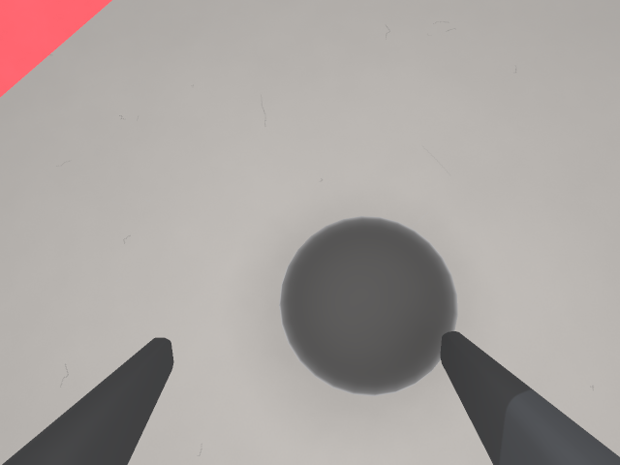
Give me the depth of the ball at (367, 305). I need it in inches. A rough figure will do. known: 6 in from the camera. 6 in
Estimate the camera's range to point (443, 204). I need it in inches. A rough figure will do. 10 in
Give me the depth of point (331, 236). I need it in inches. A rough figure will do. 7 in
